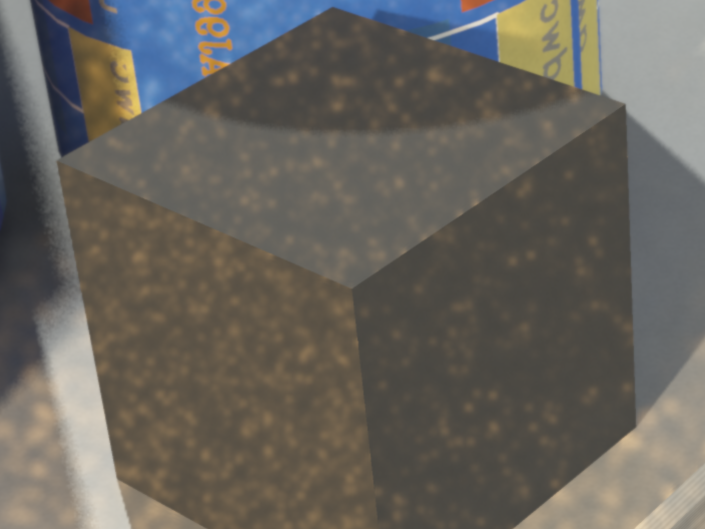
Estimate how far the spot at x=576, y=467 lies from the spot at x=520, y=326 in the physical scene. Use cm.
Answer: approx. 3 centimetres
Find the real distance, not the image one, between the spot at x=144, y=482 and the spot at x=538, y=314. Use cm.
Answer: approx. 5 centimetres
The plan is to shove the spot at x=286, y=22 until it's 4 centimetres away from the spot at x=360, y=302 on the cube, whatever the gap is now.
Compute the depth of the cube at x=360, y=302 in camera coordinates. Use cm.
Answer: approx. 22 centimetres
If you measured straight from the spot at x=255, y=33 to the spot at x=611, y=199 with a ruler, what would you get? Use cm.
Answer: approx. 6 centimetres
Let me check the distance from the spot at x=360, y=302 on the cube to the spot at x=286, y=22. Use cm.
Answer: approx. 7 centimetres
